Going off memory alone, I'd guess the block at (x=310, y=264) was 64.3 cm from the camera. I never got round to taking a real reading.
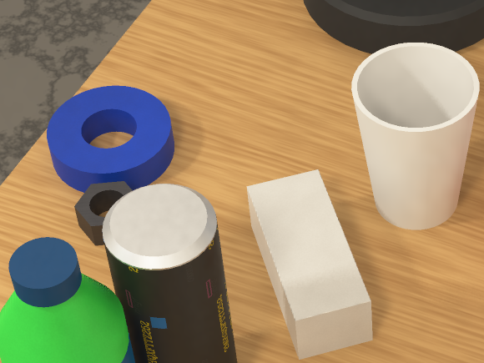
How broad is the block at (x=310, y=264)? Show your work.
Distance ≈ 91.1 cm
Edges: (269, 277), (349, 249)
Span in pixels = √((349 − 269)² + (277 − 249)²) = 85 px
Focal length ≈ 1700 px
Actual span = distance × span in pixels ÷ focal length = 91.1 × 85 ÷ 1700 = 4.6 cm
